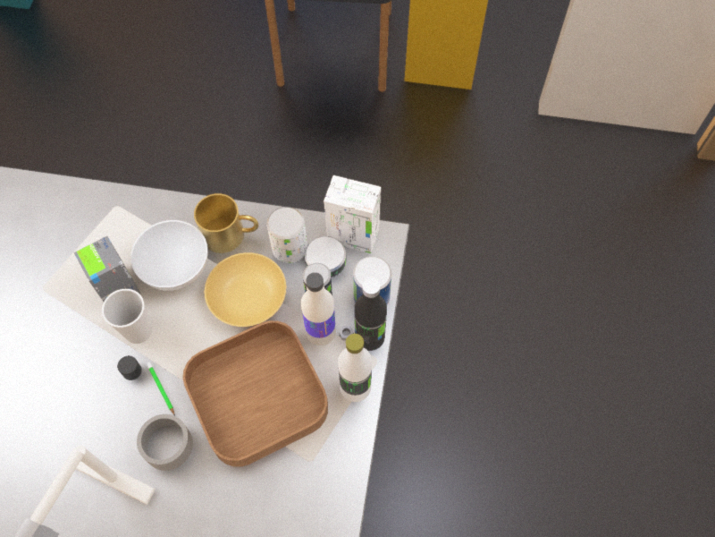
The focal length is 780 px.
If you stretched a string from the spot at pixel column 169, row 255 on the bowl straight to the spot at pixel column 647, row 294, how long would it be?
161 centimetres.
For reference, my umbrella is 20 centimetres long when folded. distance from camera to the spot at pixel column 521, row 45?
301 centimetres.
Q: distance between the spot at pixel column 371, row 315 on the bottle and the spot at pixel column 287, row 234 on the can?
26 centimetres.
